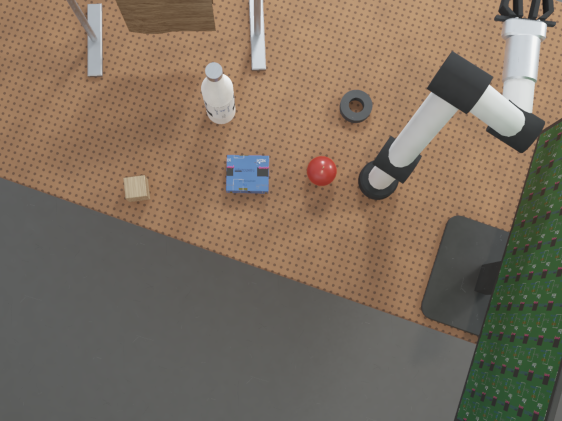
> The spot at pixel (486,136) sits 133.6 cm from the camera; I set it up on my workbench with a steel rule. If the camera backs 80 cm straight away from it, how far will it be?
213.6 cm.
